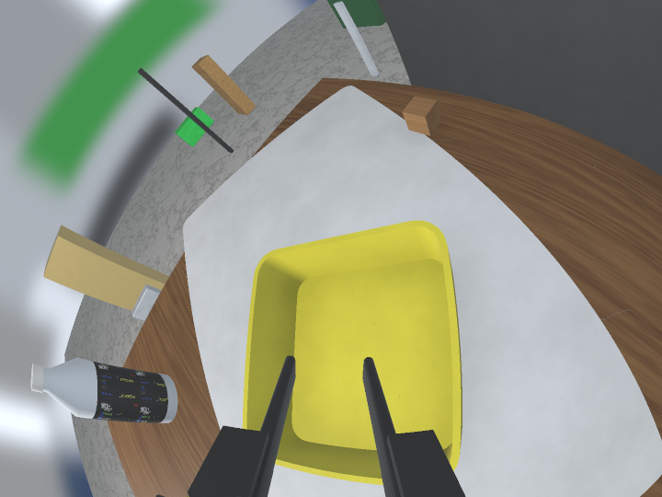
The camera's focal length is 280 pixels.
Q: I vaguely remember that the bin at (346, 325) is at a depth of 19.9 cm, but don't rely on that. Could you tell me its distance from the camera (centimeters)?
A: 21.9 centimetres
